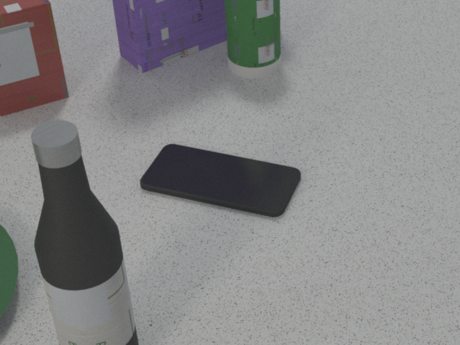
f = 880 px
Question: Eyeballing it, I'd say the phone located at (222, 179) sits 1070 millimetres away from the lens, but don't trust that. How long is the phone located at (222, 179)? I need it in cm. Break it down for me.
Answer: Distance ≈ 89.0 cm
Endpoints: (150, 165), (293, 194)
Apparent span = sqrt((293 - 150)^2 + (194 - 165)^2) = 146 px
Real span = distance * apparent span / focal length = 89.0 * 146 / 880 = 14.8 cm
